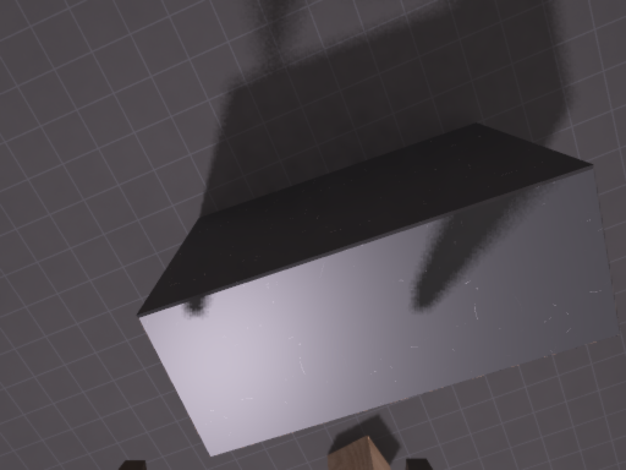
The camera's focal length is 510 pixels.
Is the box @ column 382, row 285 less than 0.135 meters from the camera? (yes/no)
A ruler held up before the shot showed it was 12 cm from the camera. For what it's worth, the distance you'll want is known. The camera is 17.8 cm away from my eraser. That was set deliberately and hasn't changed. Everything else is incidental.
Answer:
yes
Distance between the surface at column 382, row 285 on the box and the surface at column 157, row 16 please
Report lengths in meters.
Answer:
~0.124 meters
